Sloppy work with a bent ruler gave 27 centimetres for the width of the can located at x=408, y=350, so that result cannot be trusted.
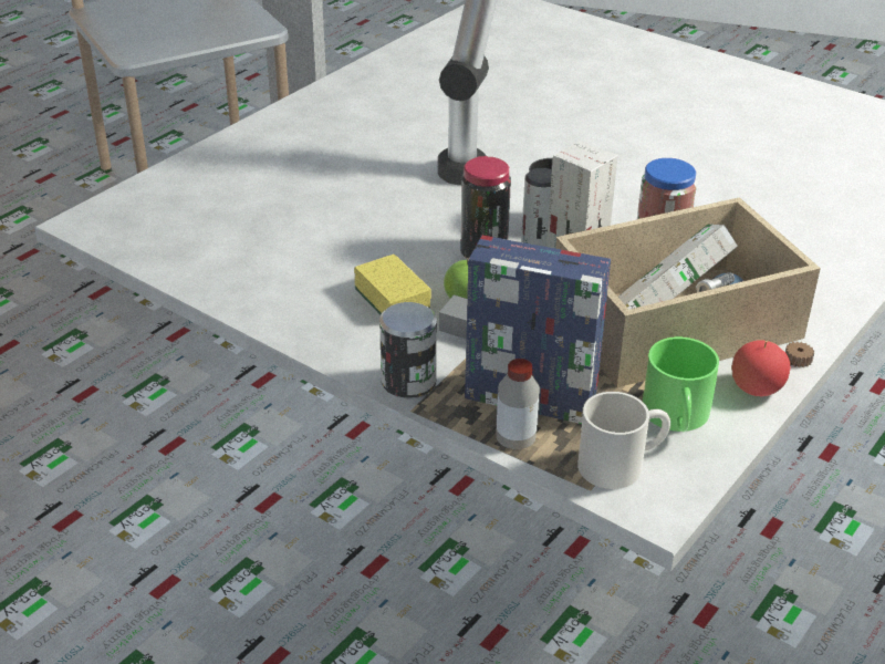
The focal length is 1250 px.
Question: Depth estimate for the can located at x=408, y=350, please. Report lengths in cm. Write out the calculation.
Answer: Physical size ≈ 7.2 cm
Endpoints: (381, 350), (436, 350)
Size in pixels = 436 - 381 = 55 px
Distance = focal length * physical size / size in pixels = 1250 * 7.2 / 55 = 163.6 cm
